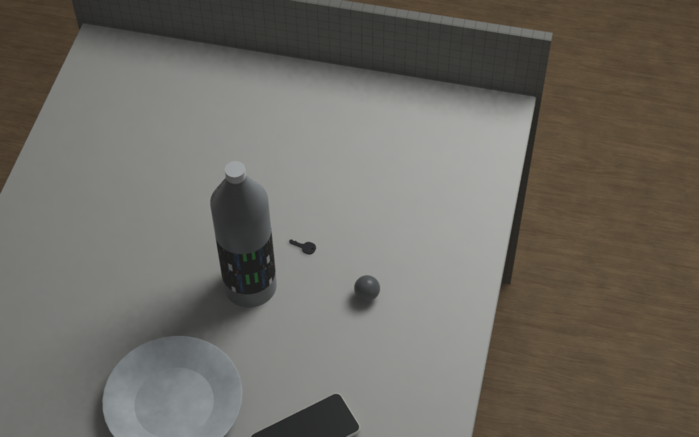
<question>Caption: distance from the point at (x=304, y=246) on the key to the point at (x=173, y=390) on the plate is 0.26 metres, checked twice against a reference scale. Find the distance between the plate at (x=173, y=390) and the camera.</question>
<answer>1.54 metres</answer>
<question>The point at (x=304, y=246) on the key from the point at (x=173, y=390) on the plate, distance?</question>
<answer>0.26 metres</answer>
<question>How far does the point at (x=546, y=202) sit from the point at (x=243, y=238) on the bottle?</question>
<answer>0.95 metres</answer>
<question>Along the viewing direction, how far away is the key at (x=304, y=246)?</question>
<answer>1.66 metres</answer>
